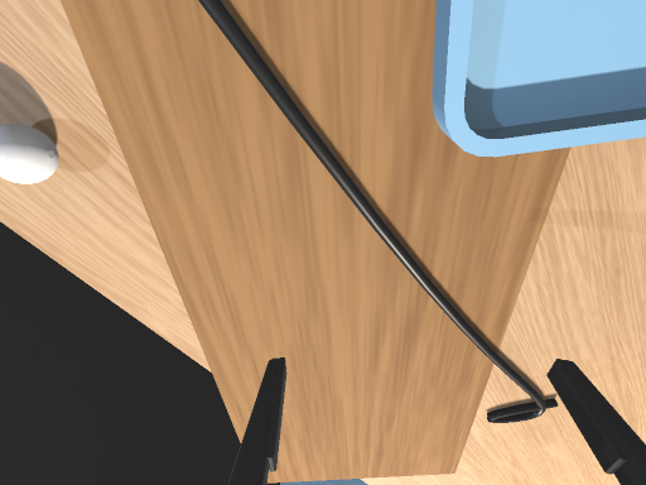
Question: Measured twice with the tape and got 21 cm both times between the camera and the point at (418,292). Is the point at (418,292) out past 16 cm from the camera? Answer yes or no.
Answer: yes

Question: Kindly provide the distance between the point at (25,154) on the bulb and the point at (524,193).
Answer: 22.4 cm

